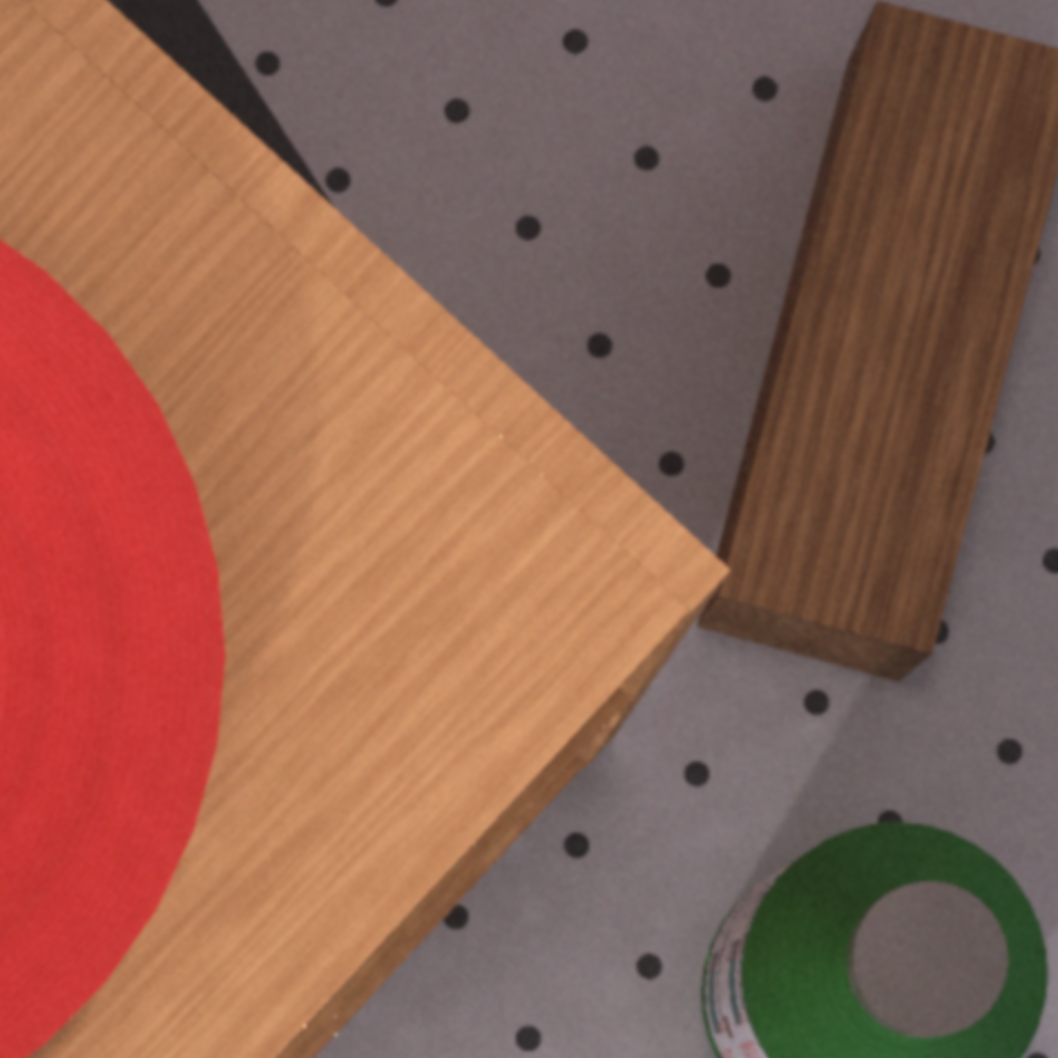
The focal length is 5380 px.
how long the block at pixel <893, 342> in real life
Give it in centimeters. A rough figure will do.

About 14 cm.

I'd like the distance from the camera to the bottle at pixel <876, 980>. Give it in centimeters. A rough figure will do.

About 104 cm.

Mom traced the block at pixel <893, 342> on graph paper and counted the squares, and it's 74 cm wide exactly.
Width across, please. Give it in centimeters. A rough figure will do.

I think there's been a mix-up: it looks like 5 cm, not 74 cm.

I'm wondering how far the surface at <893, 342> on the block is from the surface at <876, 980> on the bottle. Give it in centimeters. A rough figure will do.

About 19 cm.

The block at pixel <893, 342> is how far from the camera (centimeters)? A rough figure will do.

About 118 cm.

